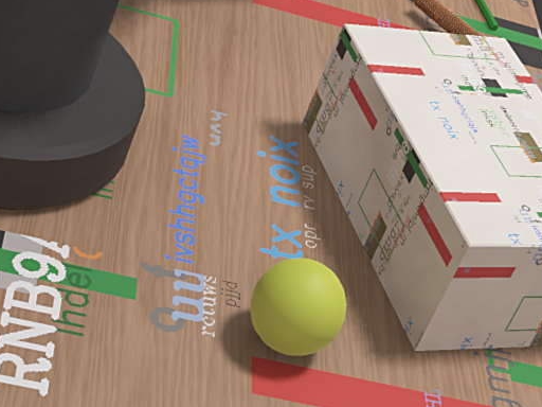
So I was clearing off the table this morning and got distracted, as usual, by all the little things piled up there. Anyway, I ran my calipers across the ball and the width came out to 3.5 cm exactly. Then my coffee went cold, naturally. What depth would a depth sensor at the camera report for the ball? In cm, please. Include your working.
Real span = 3.5 cm (given)
Endpoints: (255, 285), (340, 328)
Apparent span = √((340 − 255)² + (328 − 285)²) = 95 px
Focal length ≈ 1540 px
Distance = focal length × real span / apparent span = 1540 × 3.5 / 95 = 56.7 cm
